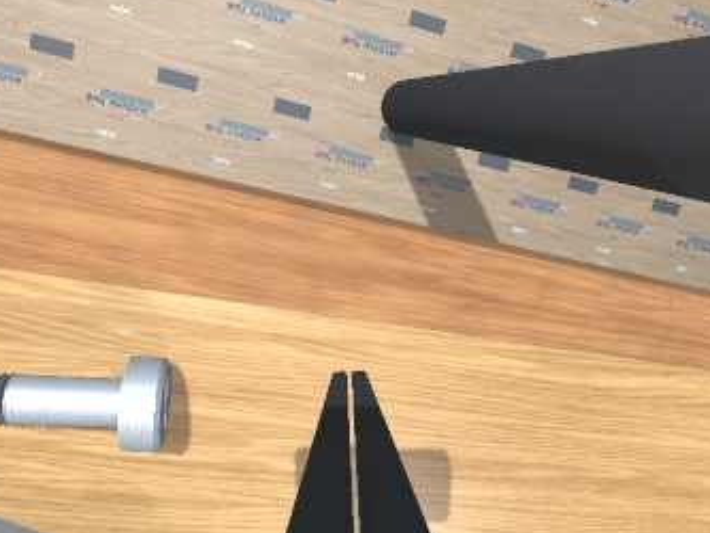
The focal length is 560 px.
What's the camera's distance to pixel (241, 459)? Approx. 262mm
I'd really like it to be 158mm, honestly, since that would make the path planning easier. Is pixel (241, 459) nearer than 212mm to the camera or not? Nope
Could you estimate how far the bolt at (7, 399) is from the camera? Approx. 208mm
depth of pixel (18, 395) Approx. 209mm
